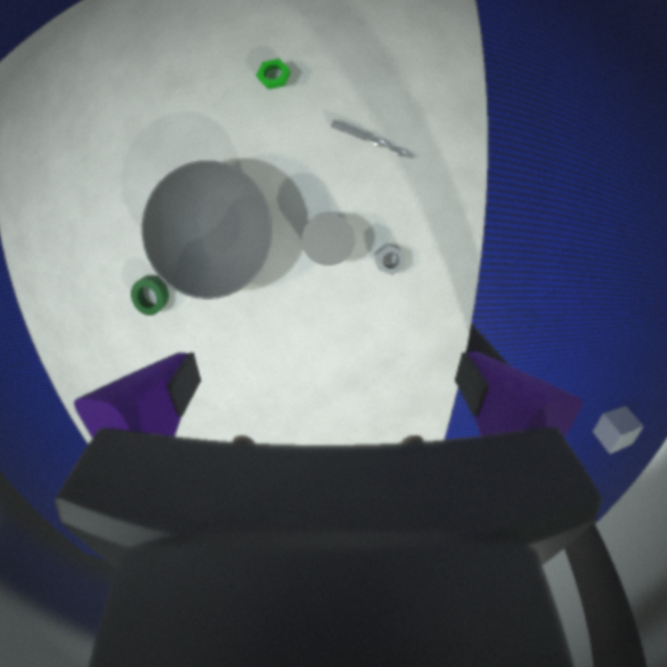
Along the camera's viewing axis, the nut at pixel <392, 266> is 357mm out.
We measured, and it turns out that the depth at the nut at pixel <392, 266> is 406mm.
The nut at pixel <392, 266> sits 406mm from the camera.
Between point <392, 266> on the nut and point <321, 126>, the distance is 212mm.
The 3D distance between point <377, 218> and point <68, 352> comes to 635mm.
